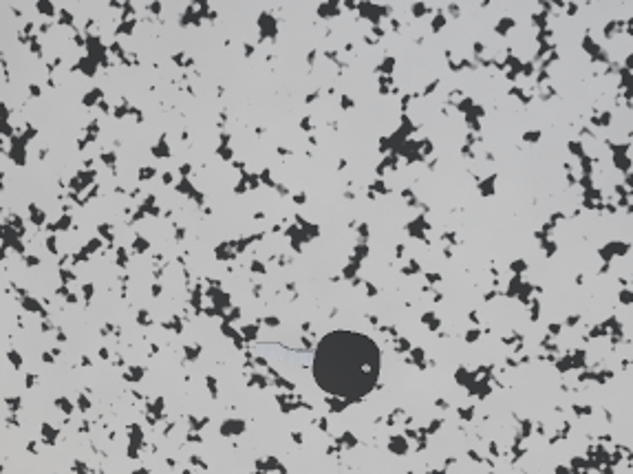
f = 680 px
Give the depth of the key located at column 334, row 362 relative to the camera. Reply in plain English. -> Roughly 28 centimeters from the viewpoint.
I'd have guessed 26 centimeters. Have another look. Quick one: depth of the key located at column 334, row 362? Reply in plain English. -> Estimated at 28 centimeters.
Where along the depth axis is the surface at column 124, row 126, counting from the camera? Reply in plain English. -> Looks like 28 centimeters.
